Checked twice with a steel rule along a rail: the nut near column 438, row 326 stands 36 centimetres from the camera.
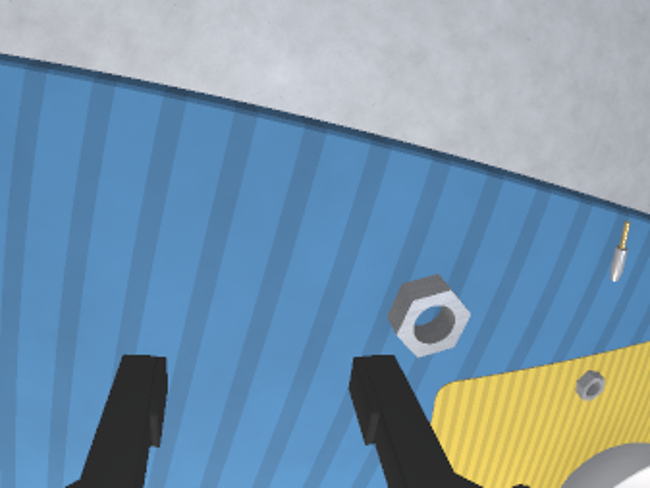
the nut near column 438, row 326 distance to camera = 36 centimetres
